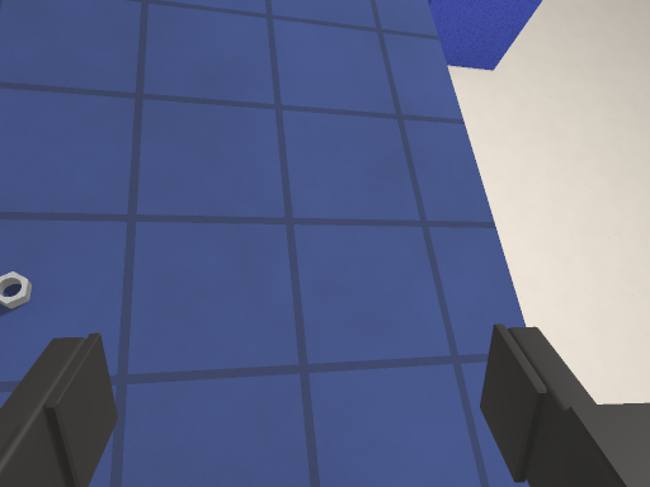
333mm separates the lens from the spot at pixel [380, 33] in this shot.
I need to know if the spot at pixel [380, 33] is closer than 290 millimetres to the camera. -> no
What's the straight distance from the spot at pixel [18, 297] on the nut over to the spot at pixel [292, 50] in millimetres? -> approx. 202 millimetres
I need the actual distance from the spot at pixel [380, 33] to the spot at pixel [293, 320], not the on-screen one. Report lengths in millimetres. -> approx. 208 millimetres
